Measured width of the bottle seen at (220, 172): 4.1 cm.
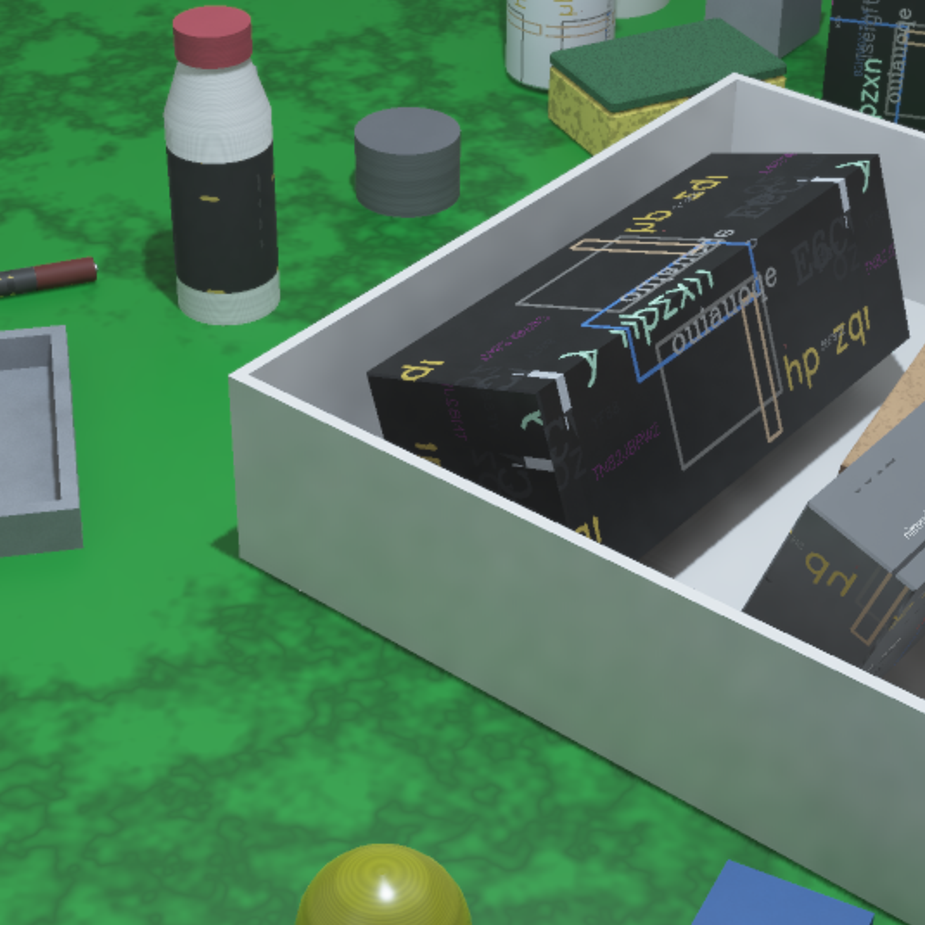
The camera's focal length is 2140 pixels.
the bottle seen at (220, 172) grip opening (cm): 4.1
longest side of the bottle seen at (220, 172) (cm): 13
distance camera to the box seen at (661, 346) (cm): 70.3
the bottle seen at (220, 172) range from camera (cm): 84.1
